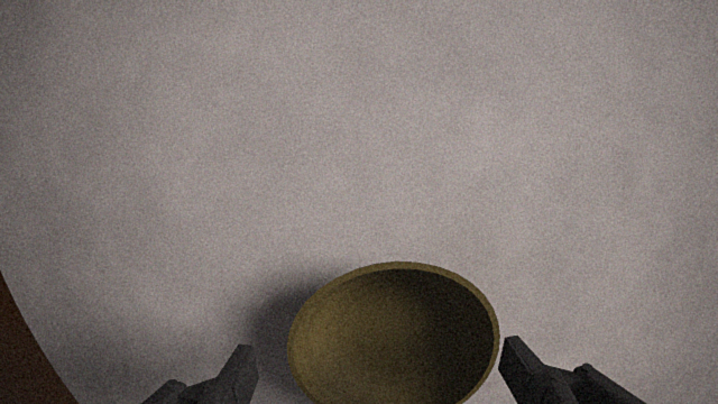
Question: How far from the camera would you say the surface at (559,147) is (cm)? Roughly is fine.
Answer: ~15cm.

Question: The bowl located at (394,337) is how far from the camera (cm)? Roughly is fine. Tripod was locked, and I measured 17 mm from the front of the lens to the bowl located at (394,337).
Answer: I think there's been a mix-up: it looks like 17cm, not 17 mm.

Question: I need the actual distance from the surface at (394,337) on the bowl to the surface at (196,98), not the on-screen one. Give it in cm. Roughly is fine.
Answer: ~15cm.

